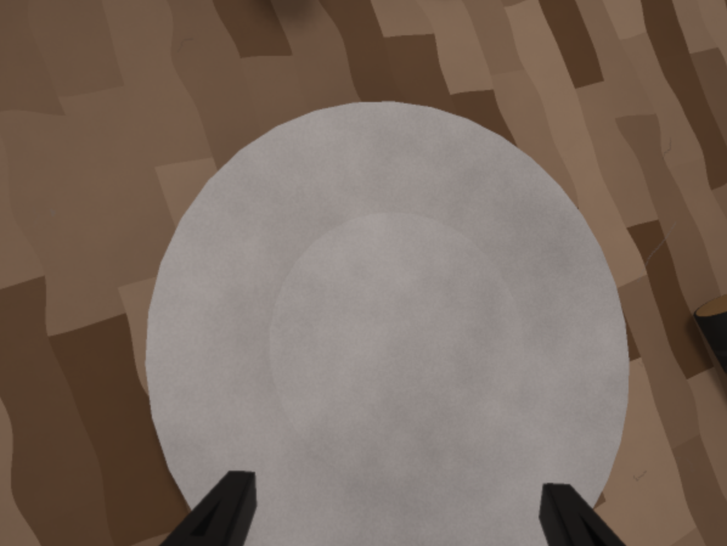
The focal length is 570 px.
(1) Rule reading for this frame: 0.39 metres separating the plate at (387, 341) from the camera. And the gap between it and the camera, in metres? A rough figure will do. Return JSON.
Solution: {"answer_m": 0.39}
